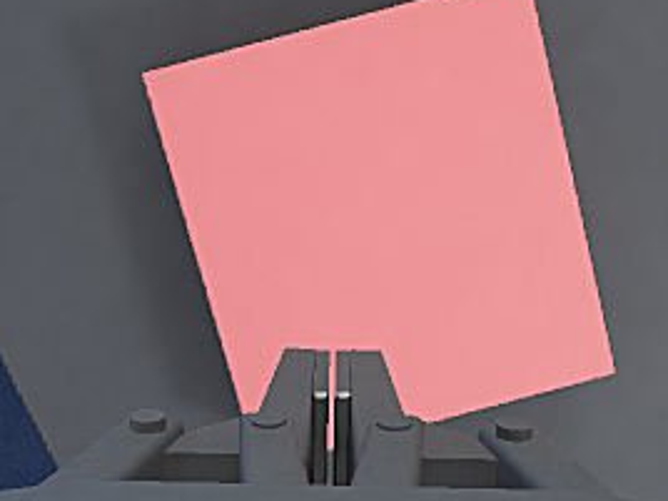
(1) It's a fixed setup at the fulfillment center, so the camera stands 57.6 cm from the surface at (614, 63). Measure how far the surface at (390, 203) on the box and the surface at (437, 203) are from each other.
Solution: About 2.7 cm.
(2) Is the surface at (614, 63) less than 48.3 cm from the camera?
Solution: No.
